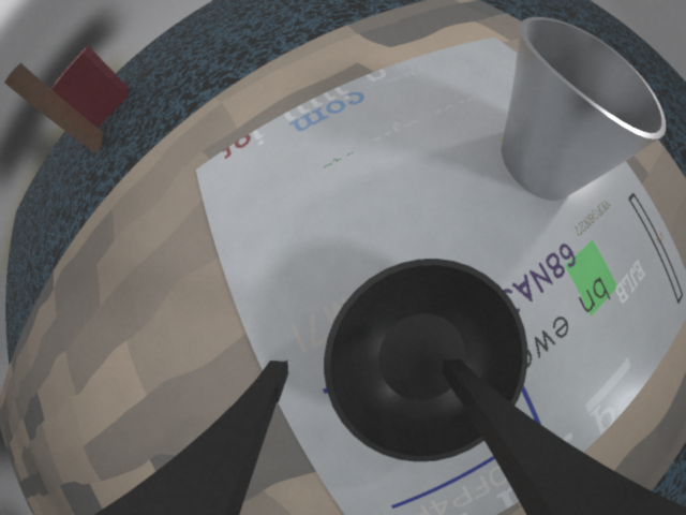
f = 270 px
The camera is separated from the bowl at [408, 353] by 13.4 cm.
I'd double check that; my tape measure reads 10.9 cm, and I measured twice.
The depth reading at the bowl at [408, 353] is 10.9 cm.
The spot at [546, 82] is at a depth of 6.2 cm.
